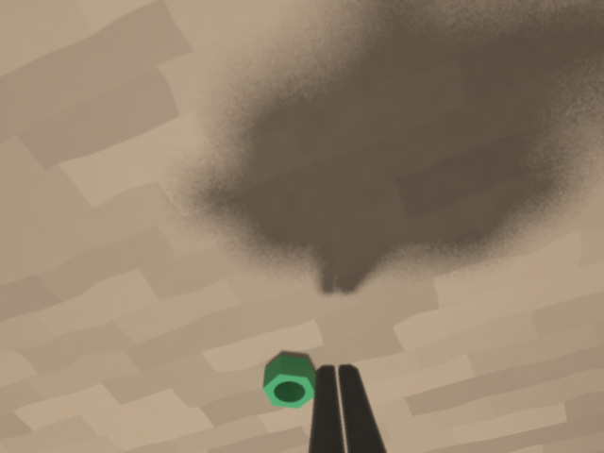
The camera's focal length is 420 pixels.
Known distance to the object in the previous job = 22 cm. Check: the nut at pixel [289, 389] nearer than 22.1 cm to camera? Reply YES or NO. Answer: YES
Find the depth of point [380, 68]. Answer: 11.9 cm
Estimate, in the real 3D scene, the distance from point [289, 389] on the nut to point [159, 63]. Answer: 13.6 cm
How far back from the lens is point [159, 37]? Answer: 11.5 cm
